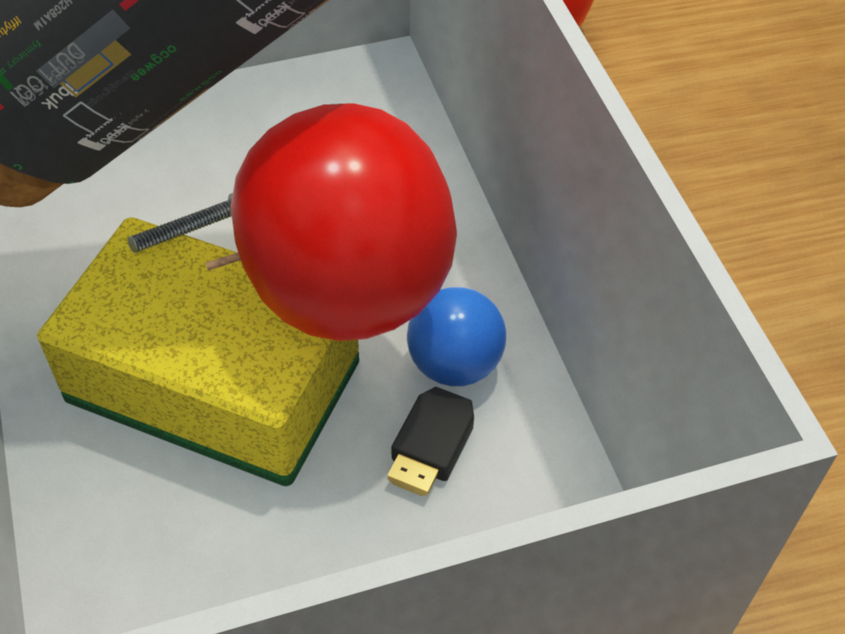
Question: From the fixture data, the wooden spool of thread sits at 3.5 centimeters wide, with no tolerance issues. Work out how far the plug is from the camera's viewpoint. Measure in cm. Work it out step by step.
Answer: True span ≈ 2.1 cm
Endpoints: (401, 426), (459, 455)
Span in the image = √((459 - 401)² + (455 - 426)²) = 65 px
Focal length ≈ 1160 px
Depth = focal length · true span / span in the image = 1160 · 2.1 / 65 = 37.5 cm
